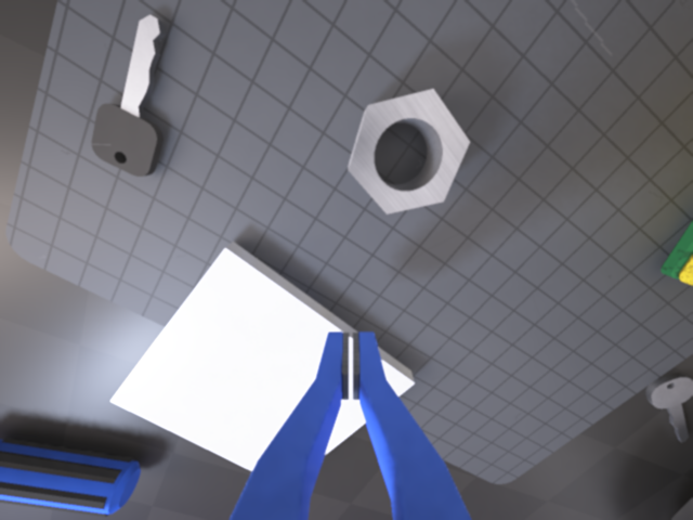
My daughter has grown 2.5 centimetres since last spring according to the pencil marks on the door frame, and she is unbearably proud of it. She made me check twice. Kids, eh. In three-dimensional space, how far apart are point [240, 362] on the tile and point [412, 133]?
11.7 centimetres

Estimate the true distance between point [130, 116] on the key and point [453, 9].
10.7 centimetres

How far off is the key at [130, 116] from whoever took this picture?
9.1 centimetres

